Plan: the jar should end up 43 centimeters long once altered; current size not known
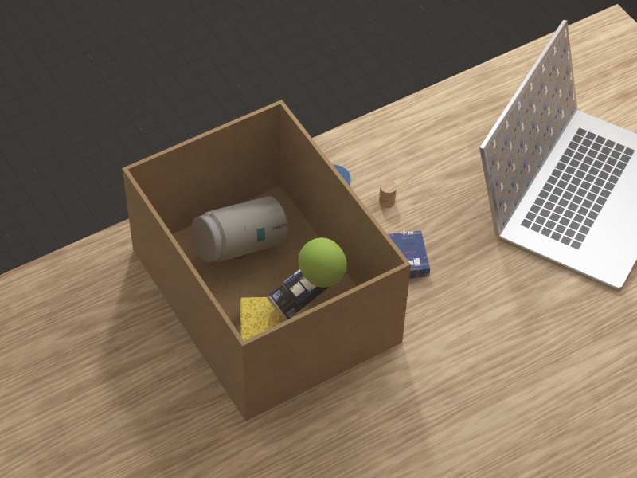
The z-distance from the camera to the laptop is 274 centimeters.
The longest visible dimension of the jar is 16 centimeters.
